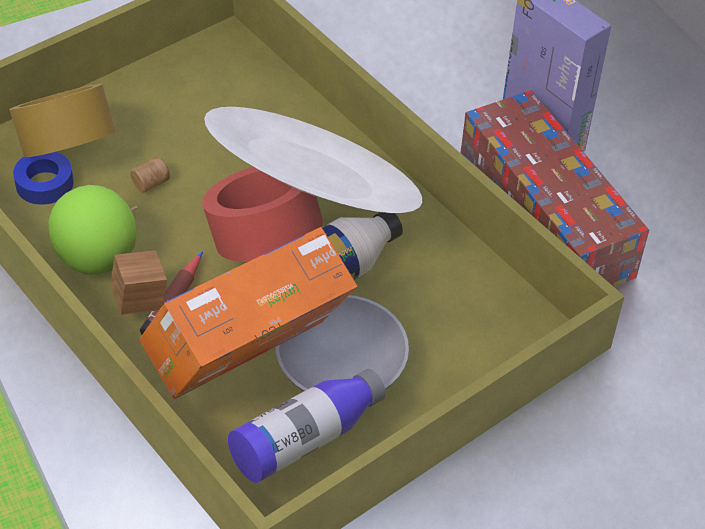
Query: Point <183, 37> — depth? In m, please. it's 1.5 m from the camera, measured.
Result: 1.5 m
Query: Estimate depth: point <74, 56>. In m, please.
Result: About 1.42 m
